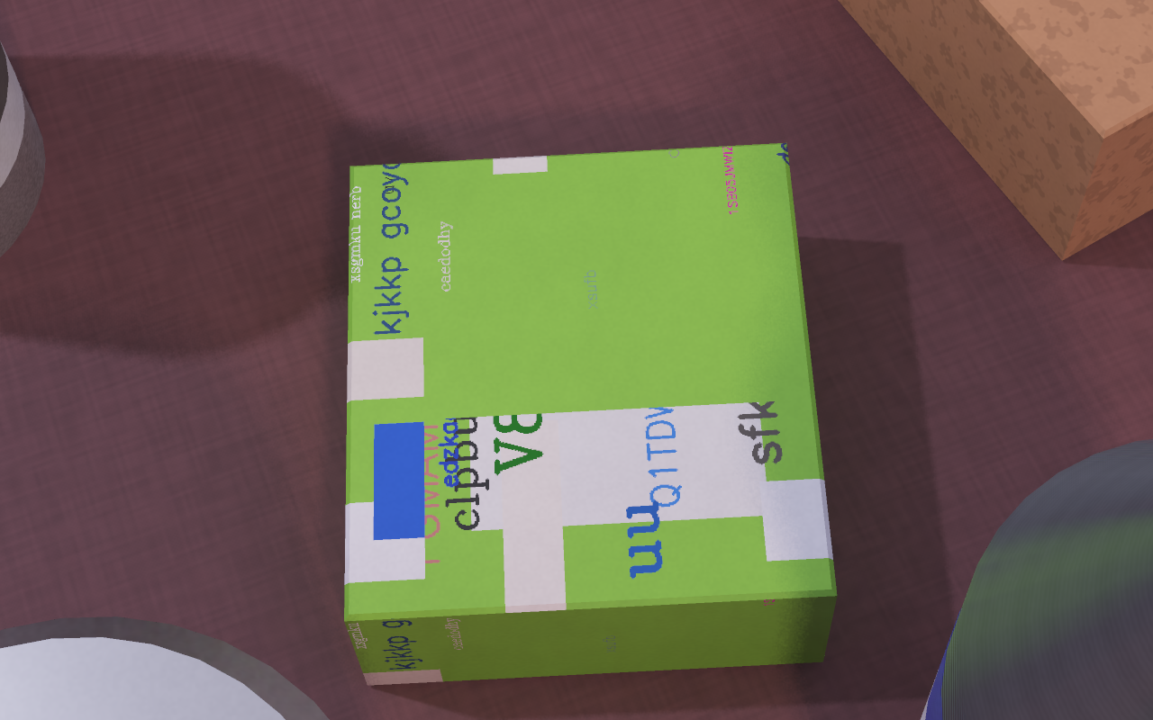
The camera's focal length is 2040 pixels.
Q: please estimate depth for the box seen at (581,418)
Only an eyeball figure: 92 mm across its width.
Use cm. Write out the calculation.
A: Actual span ≈ 7.5 cm
Edges: (347, 426), (815, 401)
Span in the image = √((815 - 347)² + (426 - 401)²) = 469 px
Depth = focal length × actual span / span in the image = 2040 × 7.5 / 469 = 32.6 cm
